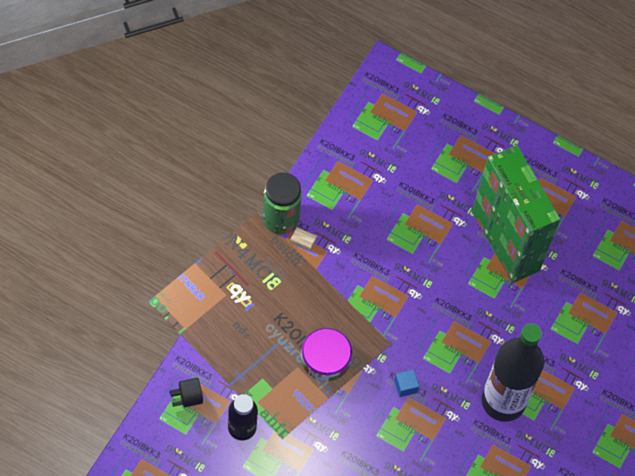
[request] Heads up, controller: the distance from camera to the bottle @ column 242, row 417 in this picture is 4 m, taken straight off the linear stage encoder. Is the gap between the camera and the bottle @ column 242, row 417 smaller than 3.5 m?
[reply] nope
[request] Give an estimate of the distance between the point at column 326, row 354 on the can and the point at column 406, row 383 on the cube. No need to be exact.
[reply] roughly 0.2 m
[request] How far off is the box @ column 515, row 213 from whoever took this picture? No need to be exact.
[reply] roughly 4.1 m
